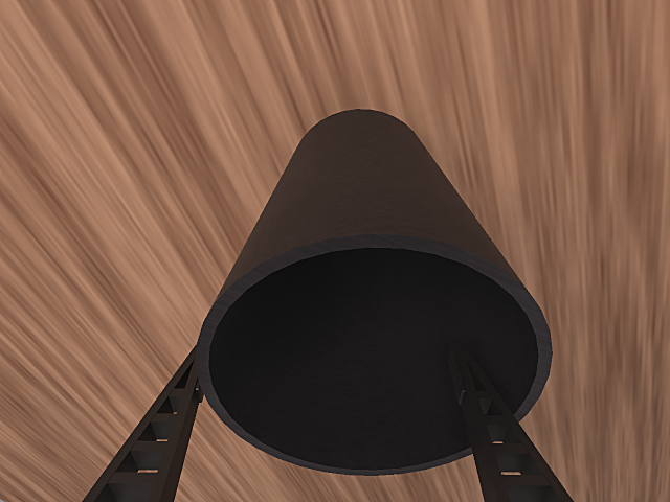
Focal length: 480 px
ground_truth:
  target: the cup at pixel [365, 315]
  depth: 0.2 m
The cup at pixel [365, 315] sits 0.2 m from the camera.
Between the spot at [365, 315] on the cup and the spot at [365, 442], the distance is 0.06 m.
